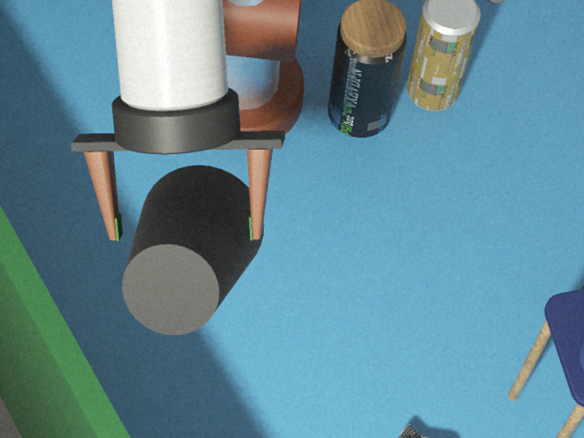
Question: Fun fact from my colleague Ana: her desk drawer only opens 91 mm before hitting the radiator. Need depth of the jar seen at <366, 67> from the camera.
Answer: 1225 mm

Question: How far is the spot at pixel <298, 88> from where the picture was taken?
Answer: 1319 mm

